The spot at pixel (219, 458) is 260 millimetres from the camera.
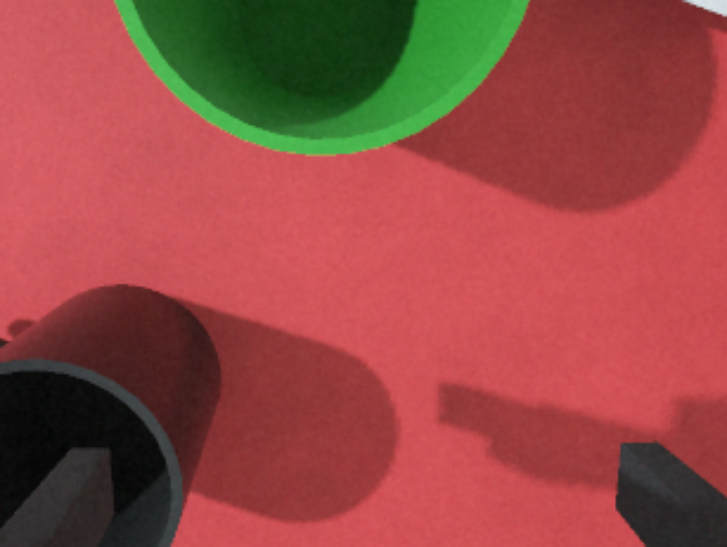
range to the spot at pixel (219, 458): 260 millimetres
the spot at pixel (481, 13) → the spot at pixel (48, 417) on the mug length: 204 millimetres
